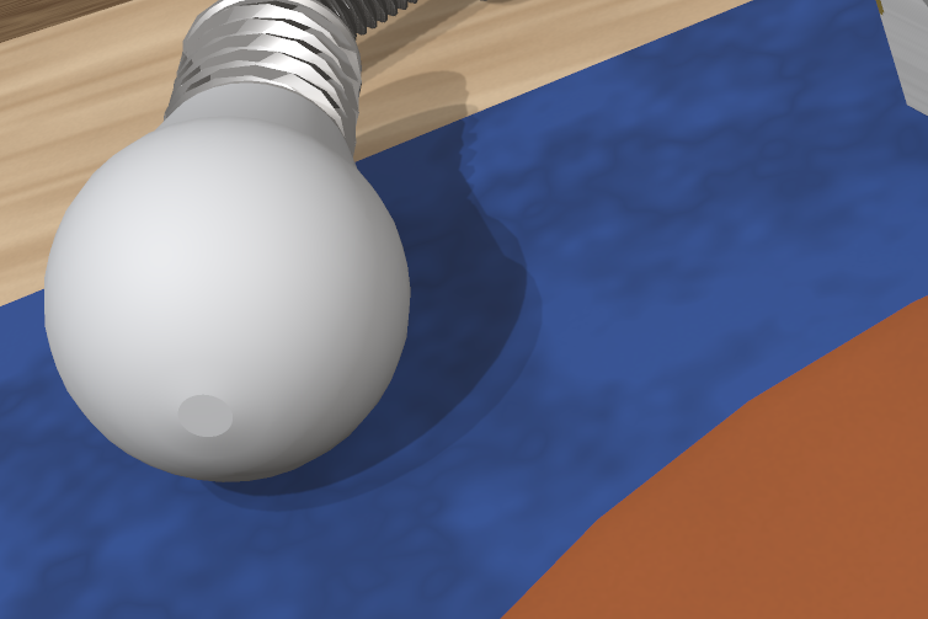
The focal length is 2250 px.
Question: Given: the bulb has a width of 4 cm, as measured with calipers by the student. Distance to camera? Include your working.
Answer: Physical span = 4.0 cm (given)
Endpoints: (45, 281), (383, 205)
Span in pixels = √((383 - 45)² + (281 - 205)²) = 346 px
Distance = focal length × physical span / span in pixels = 2250 × 4.0 / 346 = 26.0 cm
